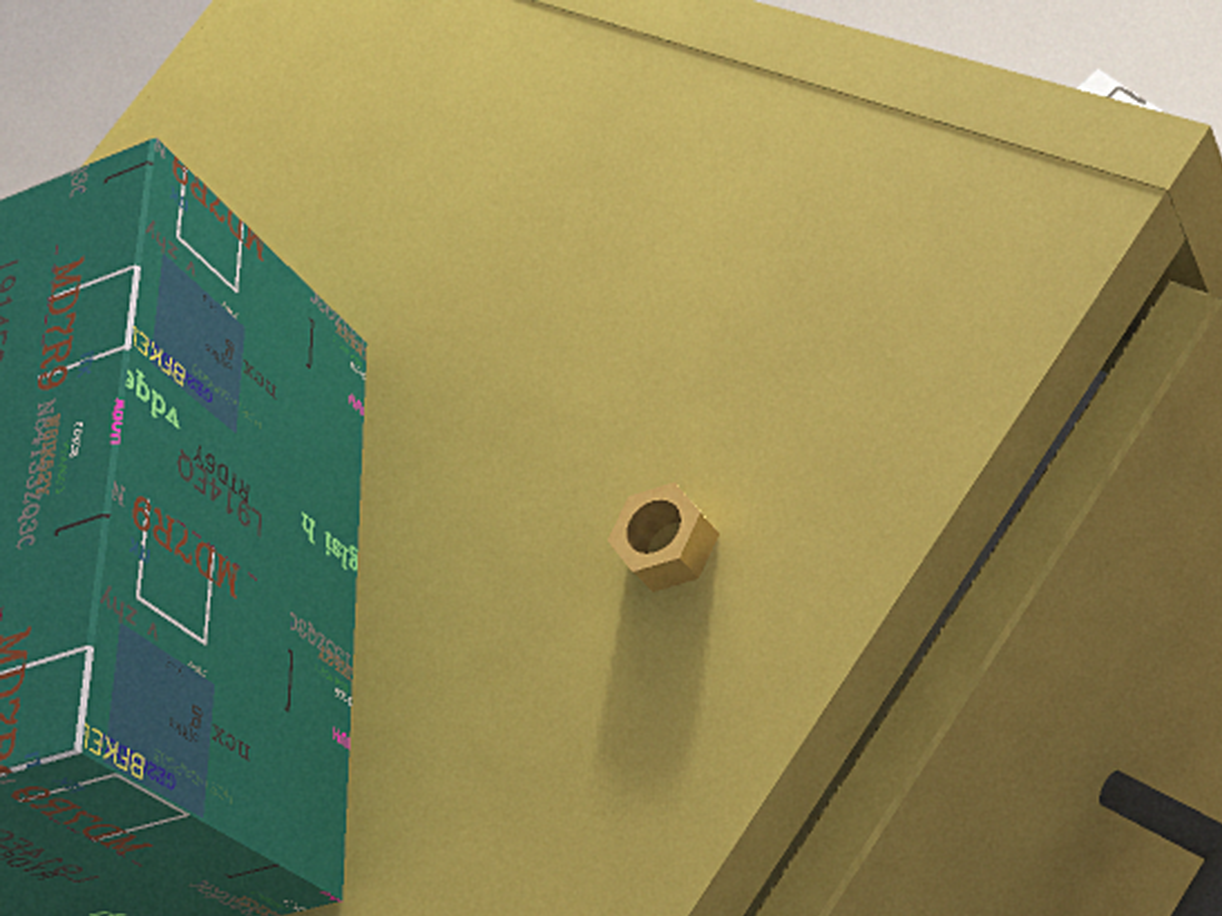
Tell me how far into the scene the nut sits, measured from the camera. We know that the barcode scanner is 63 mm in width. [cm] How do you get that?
Physical size ~ 2.0 cm
Edges: (628, 497), (698, 578)
Size in pixels = sqrt((698 - 628)**2 + (578 - 497)**2) = 107 px
Focal length ~ 1980 px
Depth = focal length * physical size / size in pixels = 1980 * 2.0 / 107 = 37.0 cm
